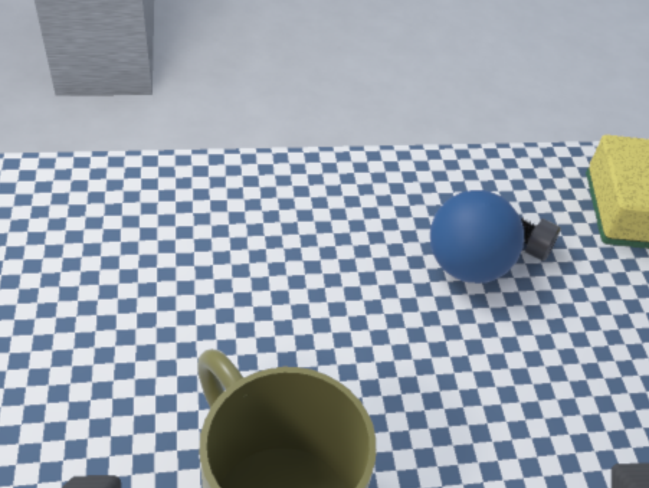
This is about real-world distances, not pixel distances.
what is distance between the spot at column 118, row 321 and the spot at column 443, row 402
roughly 7.4 in

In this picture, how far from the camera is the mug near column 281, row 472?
roughly 15.6 in

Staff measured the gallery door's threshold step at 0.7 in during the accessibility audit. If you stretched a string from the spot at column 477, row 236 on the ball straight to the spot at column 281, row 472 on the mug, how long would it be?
roughly 6.7 in

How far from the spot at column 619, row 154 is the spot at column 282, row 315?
roughly 10 in

